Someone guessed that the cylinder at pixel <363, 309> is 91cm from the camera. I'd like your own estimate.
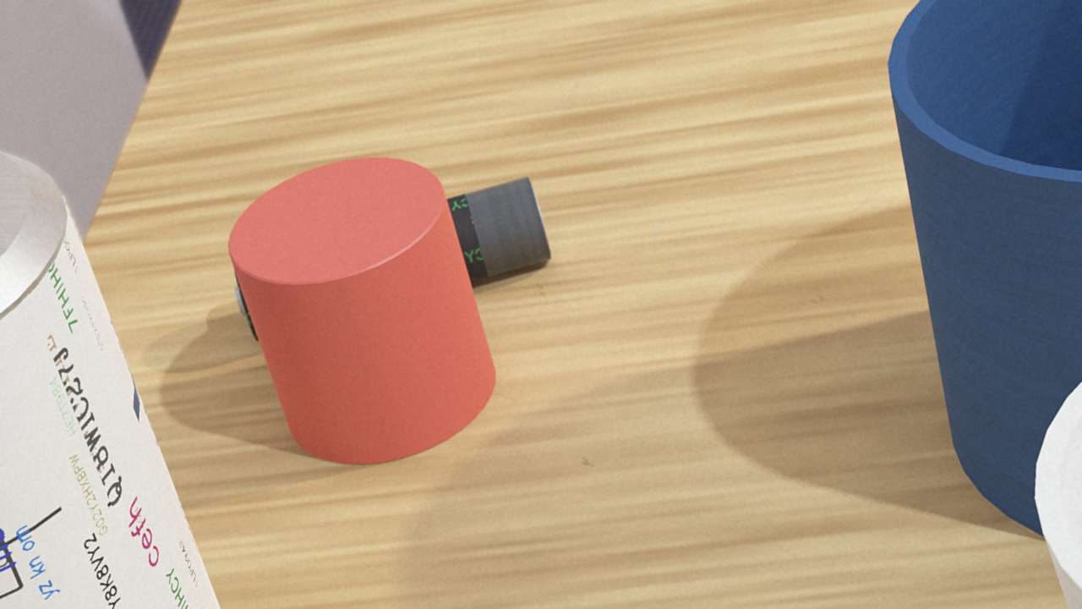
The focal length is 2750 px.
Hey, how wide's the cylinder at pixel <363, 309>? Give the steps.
Depth ≈ 53.3 cm
Opposite edges: (260, 341), (469, 280)
Apparent size = √((469 − 260)² + (341 − 280)²) = 218 px
Actual size = depth × apparent size / focal length = 53.3 × 218 / 2750 = 4.2 cm
